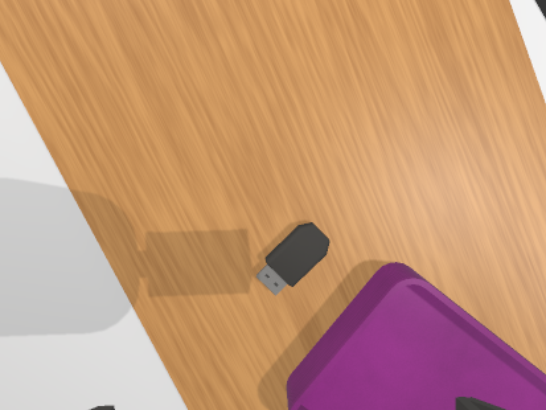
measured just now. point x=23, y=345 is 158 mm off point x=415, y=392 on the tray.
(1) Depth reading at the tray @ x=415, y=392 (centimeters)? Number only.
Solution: 18
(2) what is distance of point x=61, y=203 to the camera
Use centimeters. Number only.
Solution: 17.2
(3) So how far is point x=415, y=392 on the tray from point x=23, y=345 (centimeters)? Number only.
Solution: 15.8
